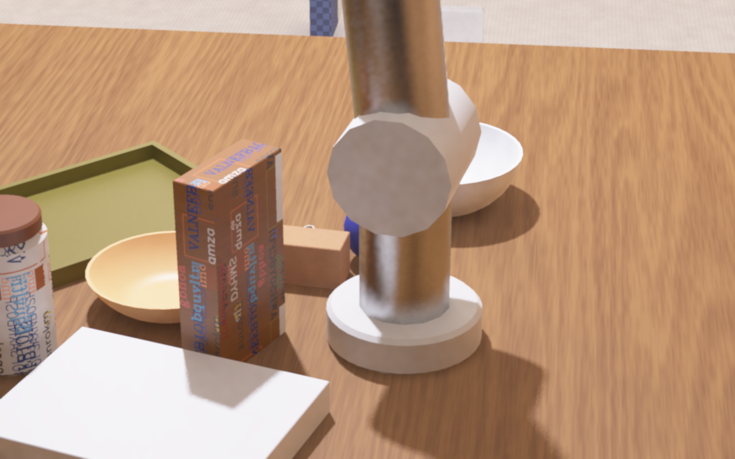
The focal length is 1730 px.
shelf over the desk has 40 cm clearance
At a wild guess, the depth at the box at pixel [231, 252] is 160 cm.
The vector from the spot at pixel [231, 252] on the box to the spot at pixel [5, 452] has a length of 24 cm.
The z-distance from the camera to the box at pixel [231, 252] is 140 cm.
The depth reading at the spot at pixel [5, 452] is 132 cm.
